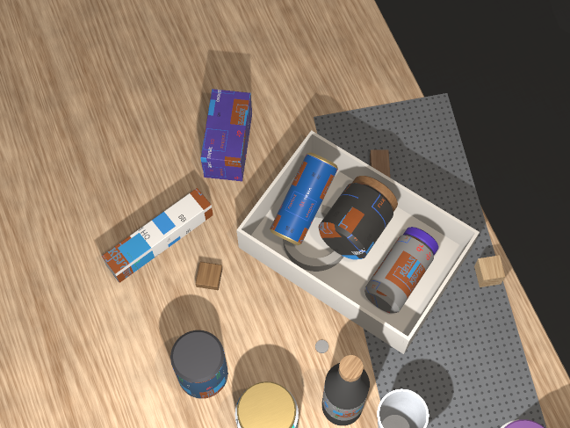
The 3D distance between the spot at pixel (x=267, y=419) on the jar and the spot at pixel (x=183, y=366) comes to 14 cm.
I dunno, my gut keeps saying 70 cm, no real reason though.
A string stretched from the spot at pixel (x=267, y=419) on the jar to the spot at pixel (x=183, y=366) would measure 14 cm.
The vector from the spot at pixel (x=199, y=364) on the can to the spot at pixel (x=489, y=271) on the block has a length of 46 cm.
